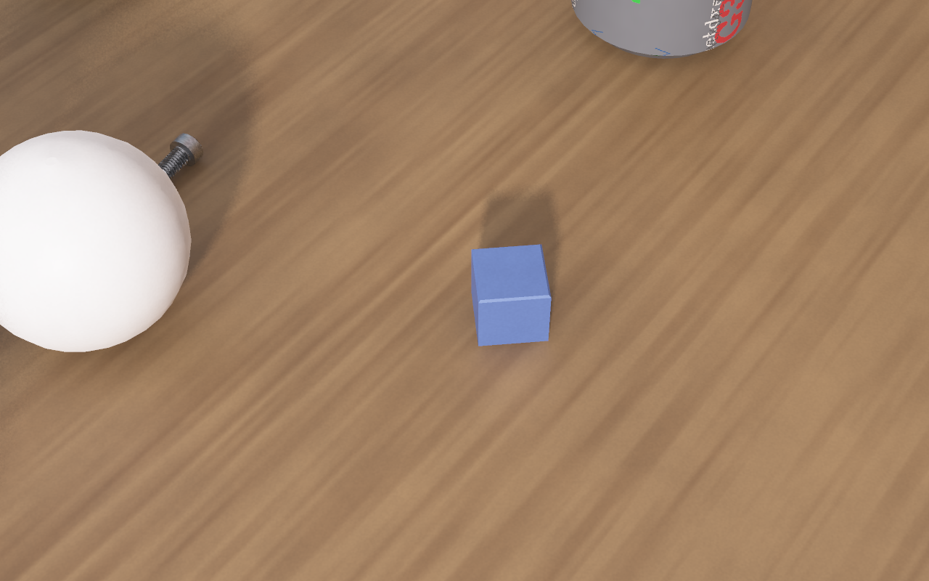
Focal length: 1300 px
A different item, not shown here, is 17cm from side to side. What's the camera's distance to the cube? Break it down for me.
Physical size ≈ 2.0 cm
Edges: (472, 298), (549, 292)
Apparent size = √((549 − 472)² + (298 − 292)²) = 77 px
Depth = focal length × physical size / apparent size = 1300 × 2.0 / 77 = 33.8 cm
